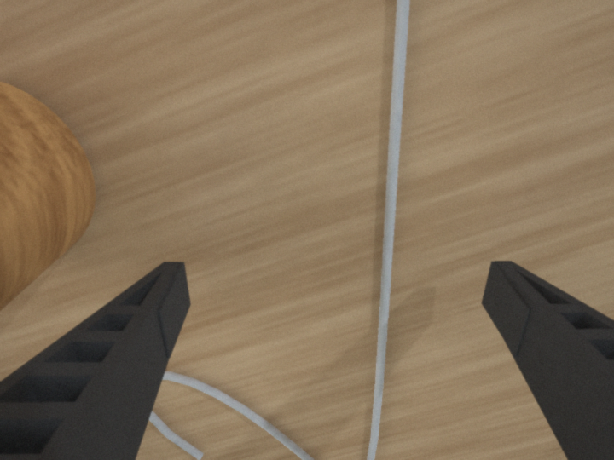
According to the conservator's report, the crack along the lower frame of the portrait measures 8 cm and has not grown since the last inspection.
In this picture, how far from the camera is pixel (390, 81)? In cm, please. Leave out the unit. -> 11.3
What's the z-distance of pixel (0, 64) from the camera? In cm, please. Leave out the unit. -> 11
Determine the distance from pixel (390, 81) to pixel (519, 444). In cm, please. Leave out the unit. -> 15.6
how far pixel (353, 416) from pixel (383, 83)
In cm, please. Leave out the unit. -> 12.5
